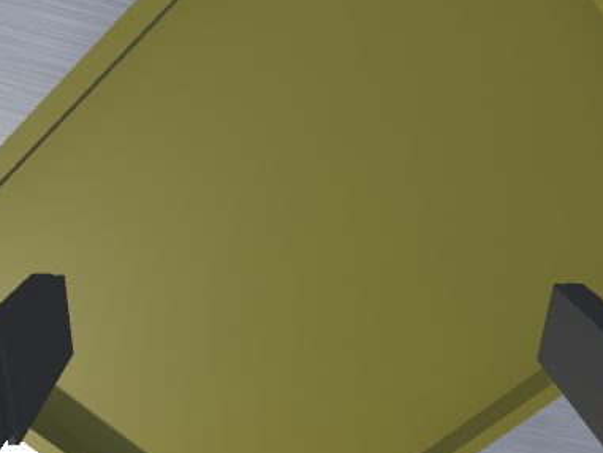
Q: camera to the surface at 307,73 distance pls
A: 0.175 m.
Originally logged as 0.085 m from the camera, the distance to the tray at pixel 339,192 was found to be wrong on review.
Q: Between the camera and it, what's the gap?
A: 0.191 m.
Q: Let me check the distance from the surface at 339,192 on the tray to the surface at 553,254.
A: 0.087 m.
